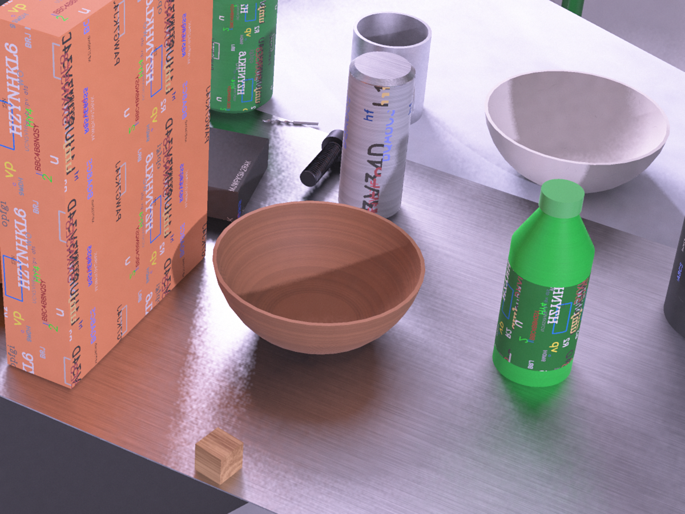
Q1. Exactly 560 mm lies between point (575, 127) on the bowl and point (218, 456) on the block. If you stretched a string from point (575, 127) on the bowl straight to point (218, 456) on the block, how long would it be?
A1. 560 mm

